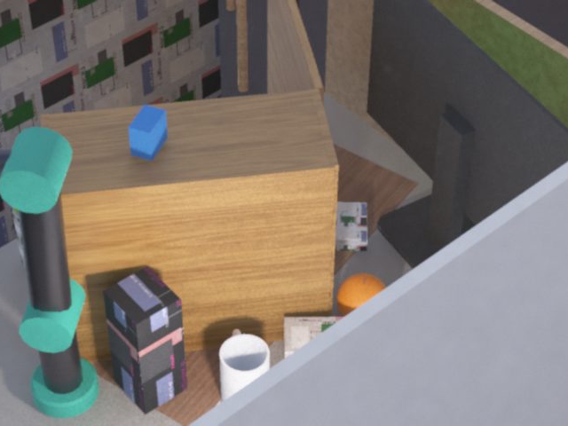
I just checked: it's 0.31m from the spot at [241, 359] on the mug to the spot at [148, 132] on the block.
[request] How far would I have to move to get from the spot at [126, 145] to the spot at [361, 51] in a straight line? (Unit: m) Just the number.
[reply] 0.58
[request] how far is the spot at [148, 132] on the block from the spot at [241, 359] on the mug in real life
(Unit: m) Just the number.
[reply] 0.31
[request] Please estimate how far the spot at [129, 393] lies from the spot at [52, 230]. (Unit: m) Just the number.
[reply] 0.29
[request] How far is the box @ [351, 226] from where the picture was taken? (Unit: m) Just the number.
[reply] 1.82
